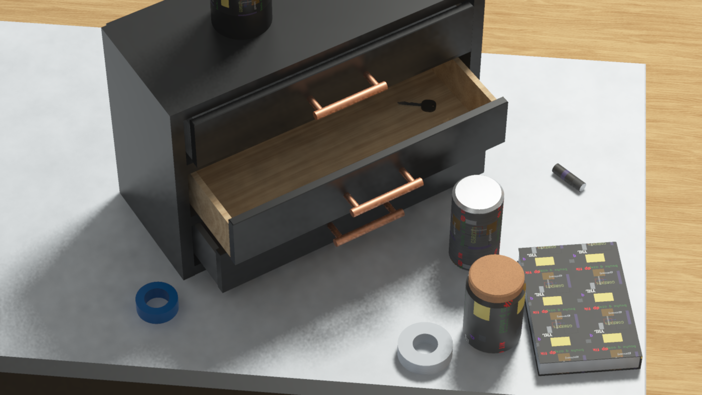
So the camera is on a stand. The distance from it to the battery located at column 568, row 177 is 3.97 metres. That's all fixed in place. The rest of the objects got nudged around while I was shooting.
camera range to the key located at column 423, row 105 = 3.89 metres
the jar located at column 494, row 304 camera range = 3.62 metres
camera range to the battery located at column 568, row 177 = 3.97 metres
